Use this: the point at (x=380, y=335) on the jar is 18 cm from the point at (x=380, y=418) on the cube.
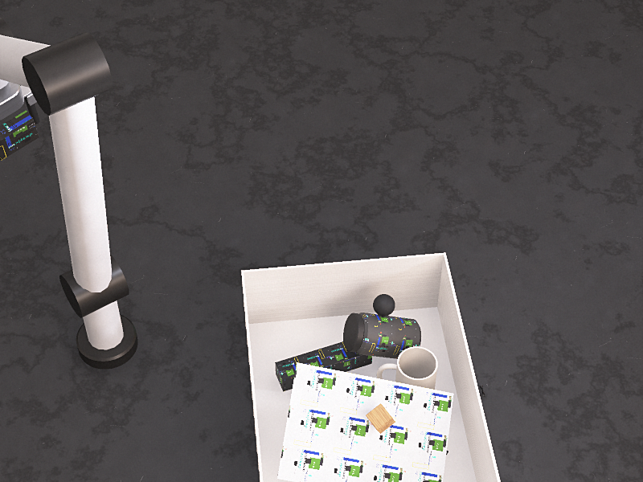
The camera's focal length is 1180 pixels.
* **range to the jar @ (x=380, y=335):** 196 cm
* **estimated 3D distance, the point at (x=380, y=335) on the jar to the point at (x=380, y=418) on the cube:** 18 cm
